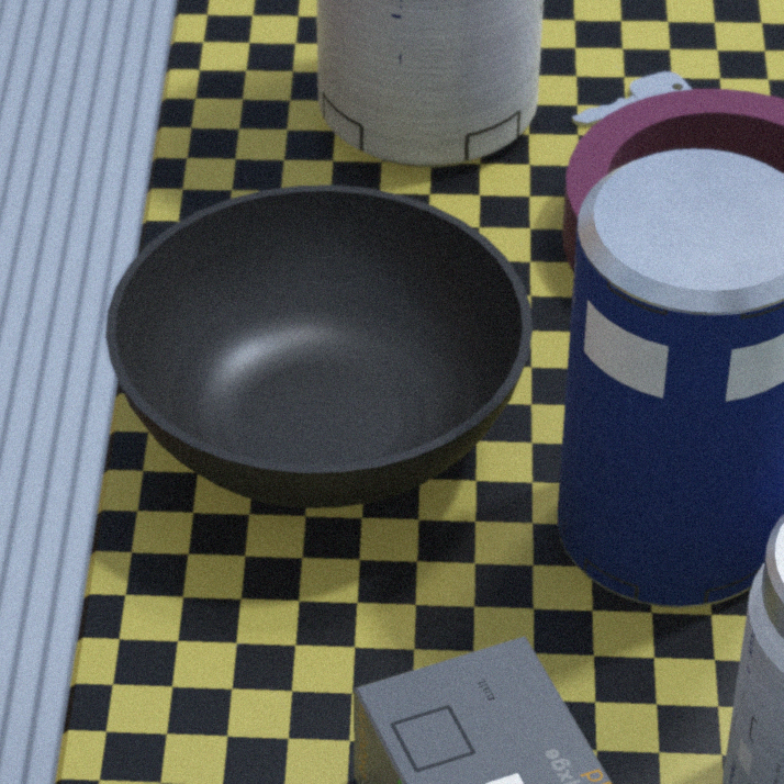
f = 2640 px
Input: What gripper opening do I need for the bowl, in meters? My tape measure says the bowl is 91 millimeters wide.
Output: 0.091m
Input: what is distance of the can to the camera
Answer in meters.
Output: ~0.507m
